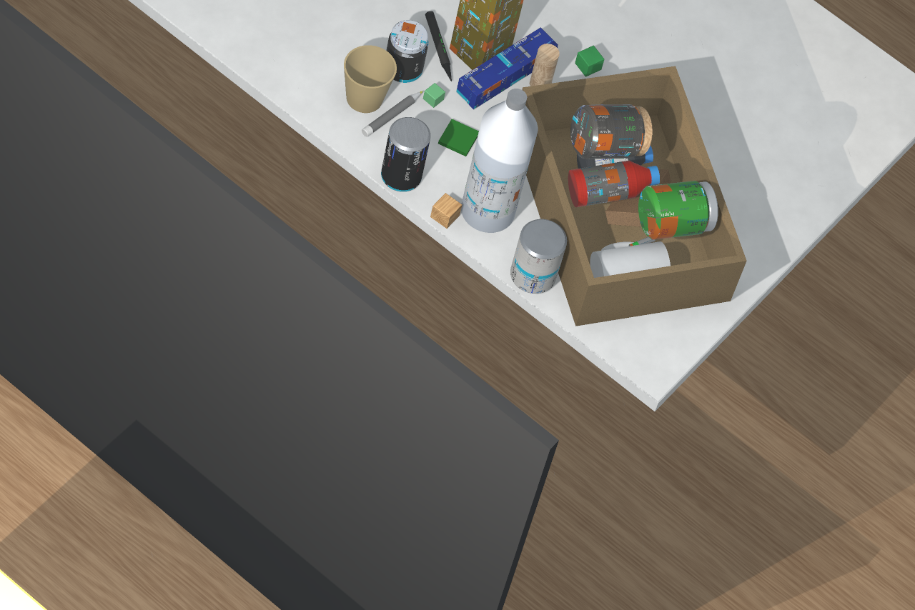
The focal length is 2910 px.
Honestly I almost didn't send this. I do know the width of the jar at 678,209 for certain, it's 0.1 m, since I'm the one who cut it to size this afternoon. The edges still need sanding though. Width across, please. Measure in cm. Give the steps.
True size ≈ 10.0 cm, as given
Answer: 10.0 cm
